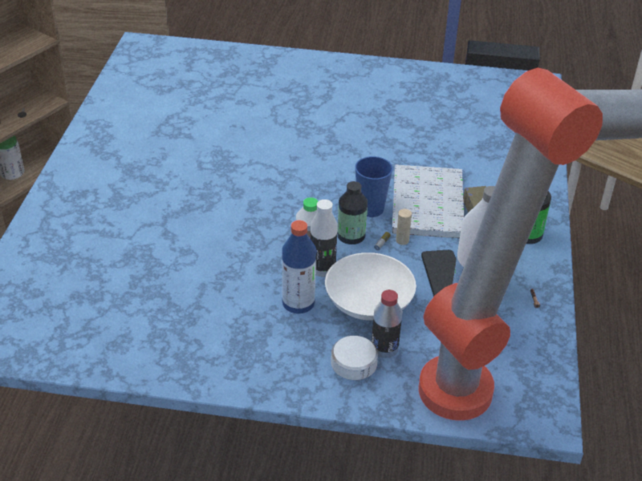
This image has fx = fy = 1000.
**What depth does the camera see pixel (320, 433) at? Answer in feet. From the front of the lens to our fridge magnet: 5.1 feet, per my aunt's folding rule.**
Around 9 feet.

